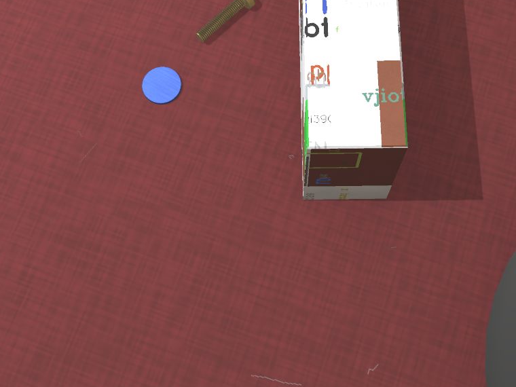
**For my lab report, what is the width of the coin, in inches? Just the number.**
0.8

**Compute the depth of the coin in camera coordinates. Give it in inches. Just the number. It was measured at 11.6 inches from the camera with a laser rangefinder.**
11.6

